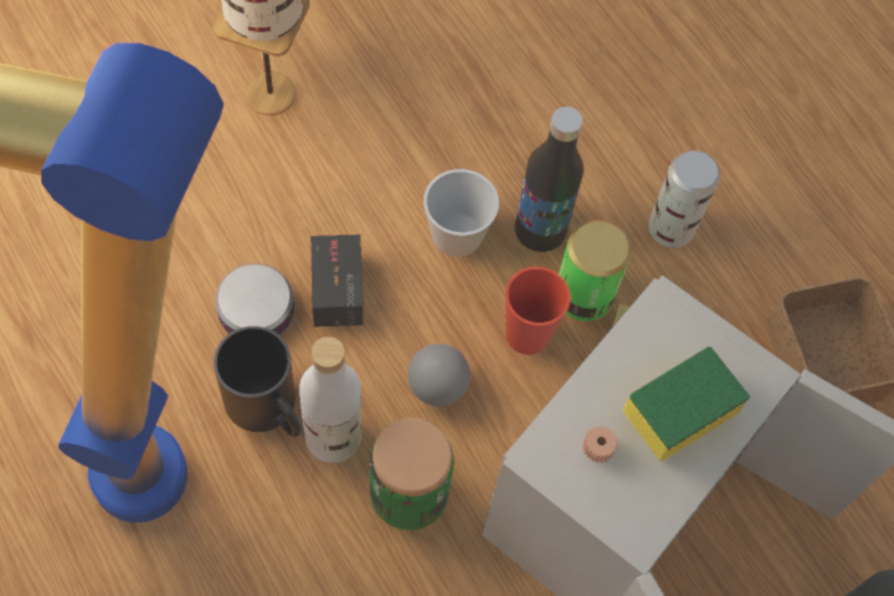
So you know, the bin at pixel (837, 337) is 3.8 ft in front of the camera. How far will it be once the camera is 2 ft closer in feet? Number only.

1.8

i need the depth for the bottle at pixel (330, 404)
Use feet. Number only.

3.3

